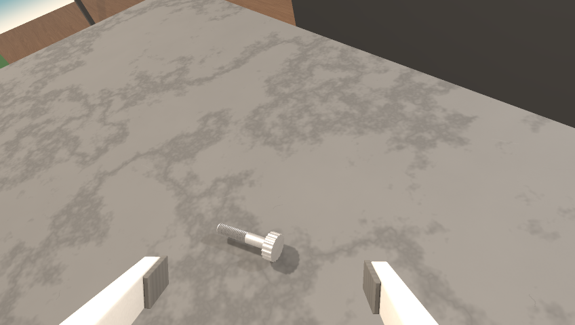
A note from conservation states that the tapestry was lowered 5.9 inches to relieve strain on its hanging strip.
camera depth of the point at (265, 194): 10.6 inches
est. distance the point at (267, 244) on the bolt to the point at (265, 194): 2.3 inches
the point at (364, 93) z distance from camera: 12.9 inches
